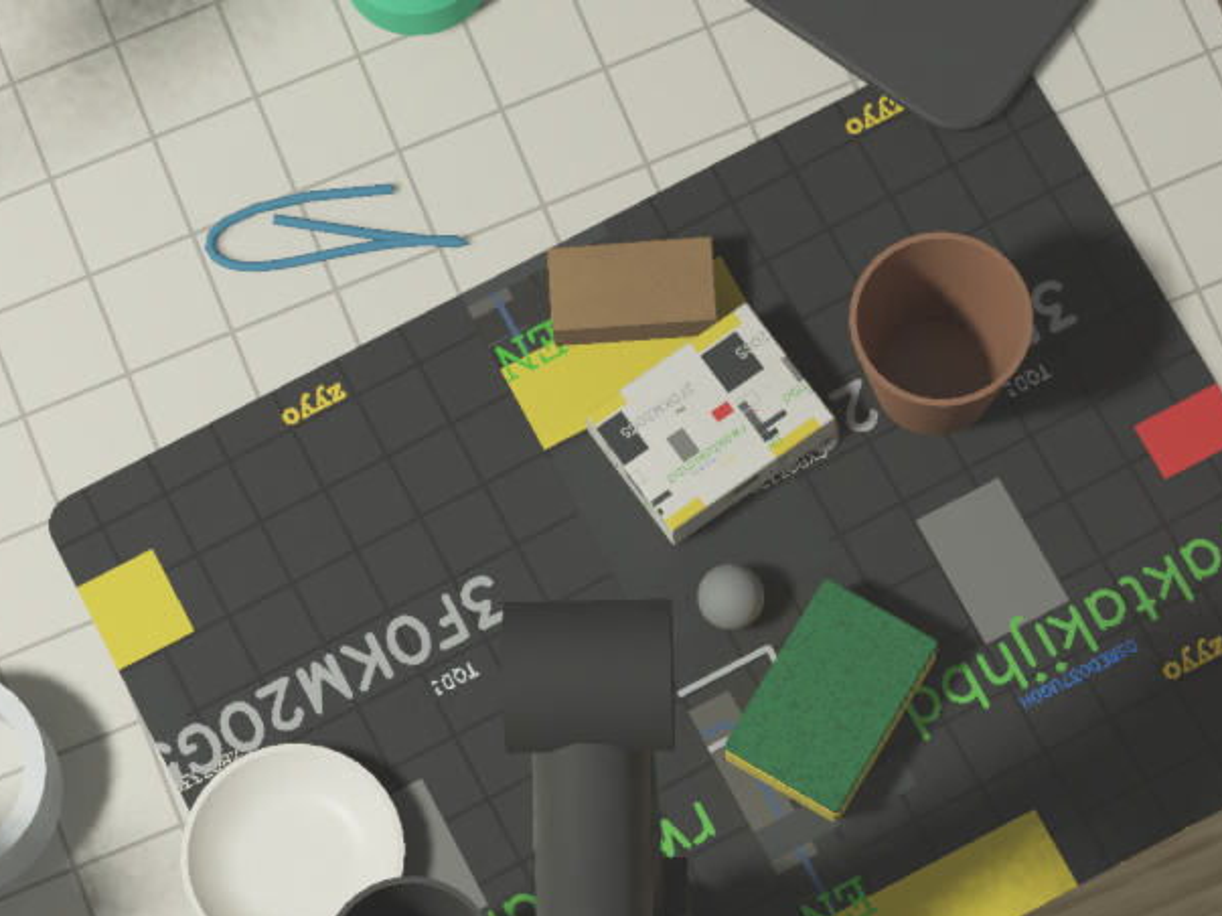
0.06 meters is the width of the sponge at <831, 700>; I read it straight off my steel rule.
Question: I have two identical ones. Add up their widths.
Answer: 0.12 meters

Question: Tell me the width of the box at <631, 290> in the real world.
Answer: about 0.04 meters

